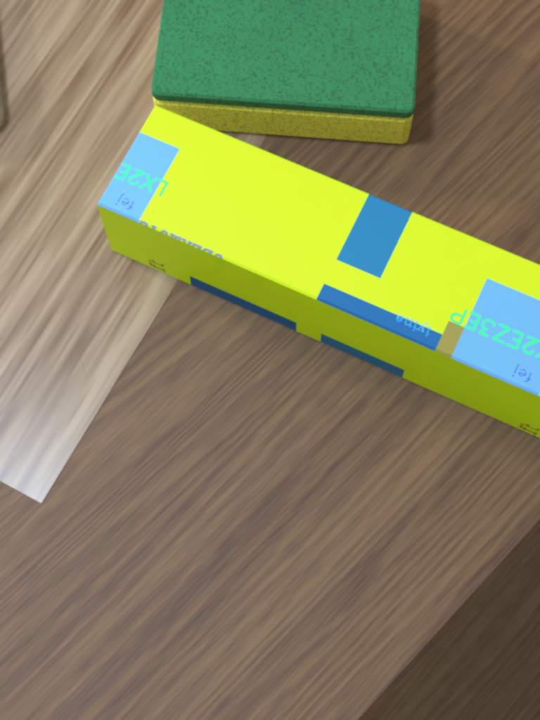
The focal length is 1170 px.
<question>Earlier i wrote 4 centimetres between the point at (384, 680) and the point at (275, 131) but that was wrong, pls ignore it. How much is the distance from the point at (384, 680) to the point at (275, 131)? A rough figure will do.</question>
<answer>23 centimetres</answer>
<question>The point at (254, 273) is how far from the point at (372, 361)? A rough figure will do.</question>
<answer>6 centimetres</answer>
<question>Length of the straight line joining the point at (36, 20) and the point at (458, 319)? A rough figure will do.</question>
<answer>24 centimetres</answer>
